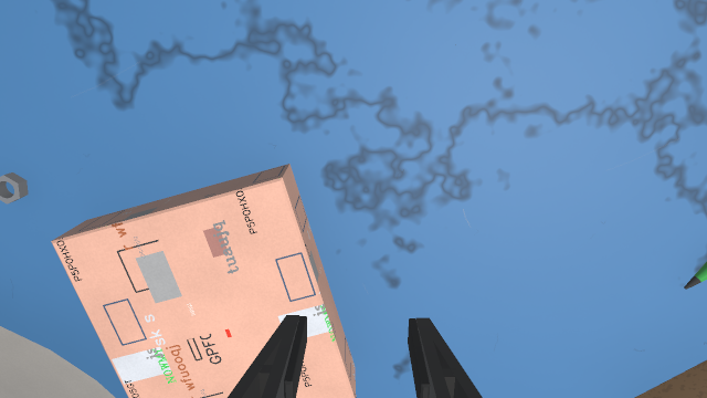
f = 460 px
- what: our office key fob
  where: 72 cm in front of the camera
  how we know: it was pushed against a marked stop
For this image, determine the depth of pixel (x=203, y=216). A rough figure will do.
Depth: 15 cm.
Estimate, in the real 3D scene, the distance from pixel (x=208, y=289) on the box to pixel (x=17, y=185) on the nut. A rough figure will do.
Roughly 8 cm.
